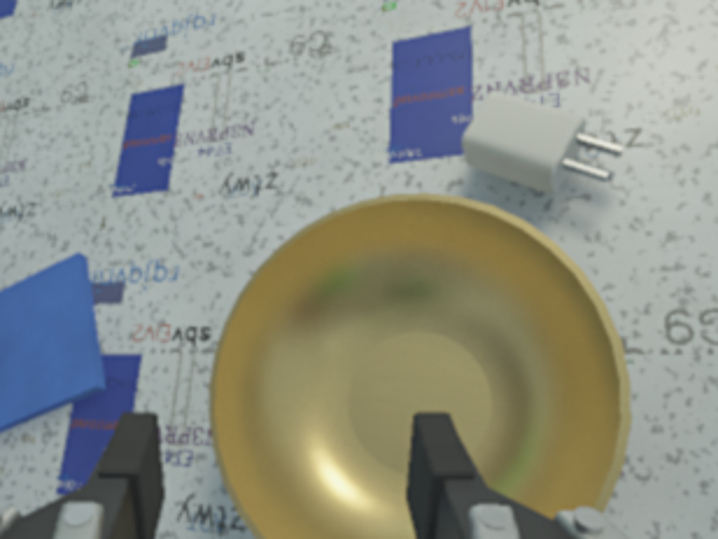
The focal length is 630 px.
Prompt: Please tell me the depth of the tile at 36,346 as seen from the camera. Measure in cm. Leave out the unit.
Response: 34.7

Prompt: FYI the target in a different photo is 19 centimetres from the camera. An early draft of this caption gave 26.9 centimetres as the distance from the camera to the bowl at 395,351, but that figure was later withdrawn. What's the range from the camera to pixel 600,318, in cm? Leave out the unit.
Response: 23.3

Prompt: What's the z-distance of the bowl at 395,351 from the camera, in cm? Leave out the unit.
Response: 29.4

